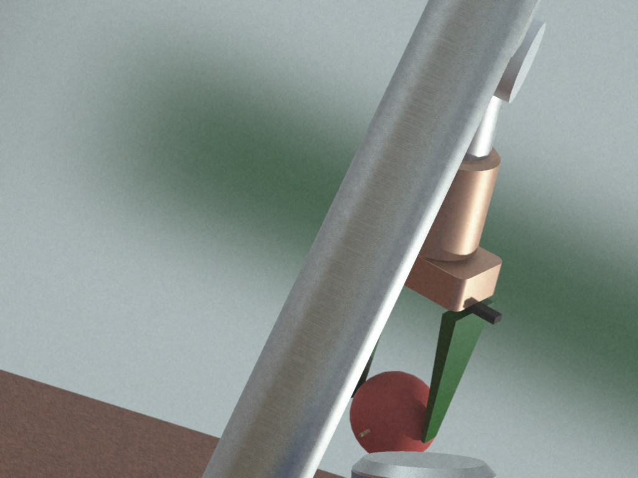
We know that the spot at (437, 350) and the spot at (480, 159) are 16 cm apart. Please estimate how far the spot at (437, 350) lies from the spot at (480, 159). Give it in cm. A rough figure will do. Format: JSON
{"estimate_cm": 16}
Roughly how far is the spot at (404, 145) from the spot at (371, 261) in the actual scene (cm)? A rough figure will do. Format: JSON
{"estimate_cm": 6}
